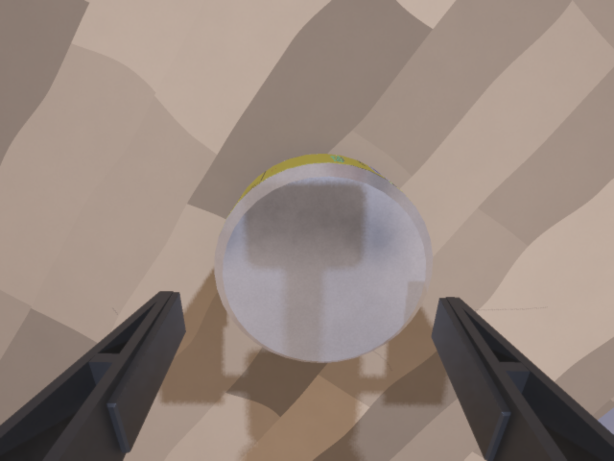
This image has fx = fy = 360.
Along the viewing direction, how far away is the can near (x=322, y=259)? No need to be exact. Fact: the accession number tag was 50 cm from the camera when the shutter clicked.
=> 13 cm.
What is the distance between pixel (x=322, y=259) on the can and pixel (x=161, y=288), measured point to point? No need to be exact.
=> 9 cm.
